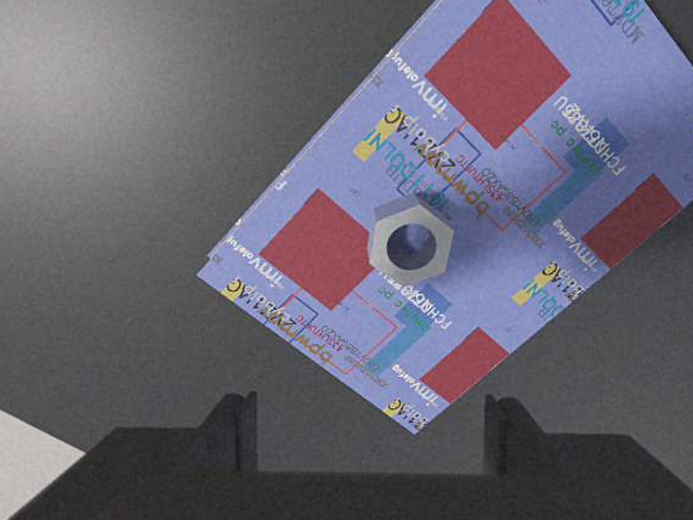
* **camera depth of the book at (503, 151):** 214 mm.
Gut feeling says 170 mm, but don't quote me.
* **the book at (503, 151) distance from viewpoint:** 214 mm.
